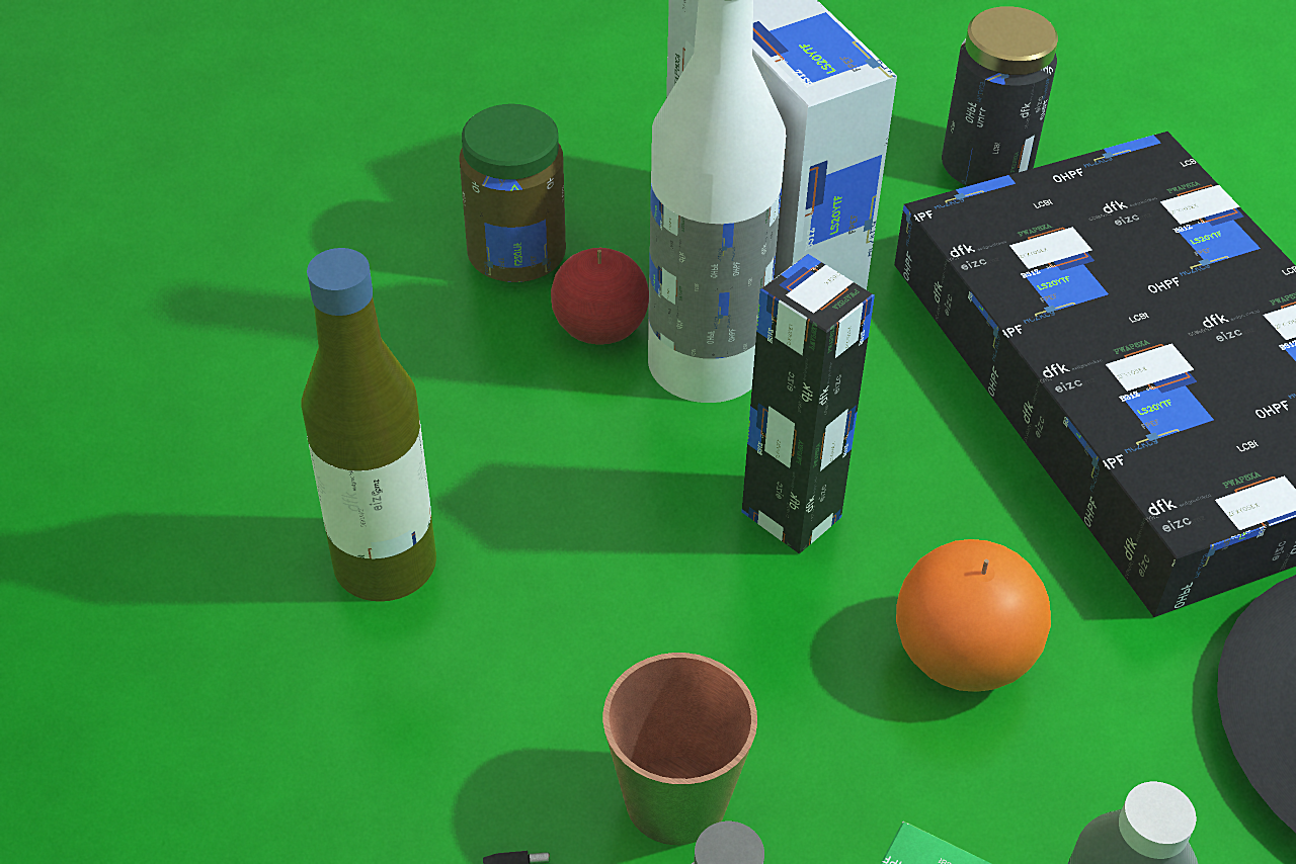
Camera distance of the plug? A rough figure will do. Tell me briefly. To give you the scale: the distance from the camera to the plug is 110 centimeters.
That's given as 110 centimeters.
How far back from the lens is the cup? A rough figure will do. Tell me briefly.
It's 115 centimeters away.
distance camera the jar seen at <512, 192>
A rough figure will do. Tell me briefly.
138 centimeters from the camera.
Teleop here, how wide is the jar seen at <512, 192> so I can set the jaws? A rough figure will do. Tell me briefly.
8 centimeters wide.
